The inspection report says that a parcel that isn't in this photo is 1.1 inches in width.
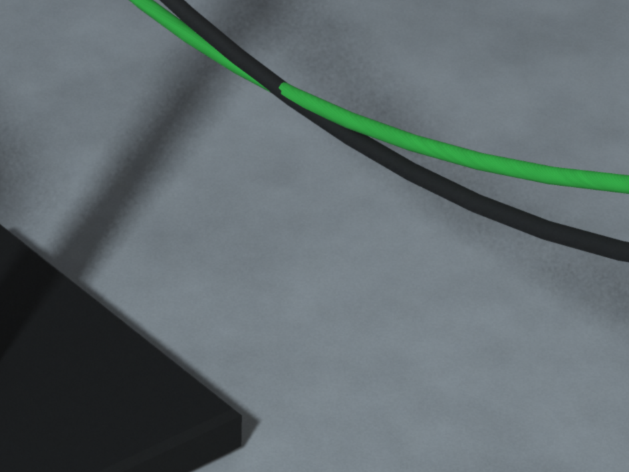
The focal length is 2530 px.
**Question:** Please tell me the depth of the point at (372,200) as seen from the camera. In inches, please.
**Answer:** 32.6 inches.

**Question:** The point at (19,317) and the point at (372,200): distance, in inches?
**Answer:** 5.5 inches.

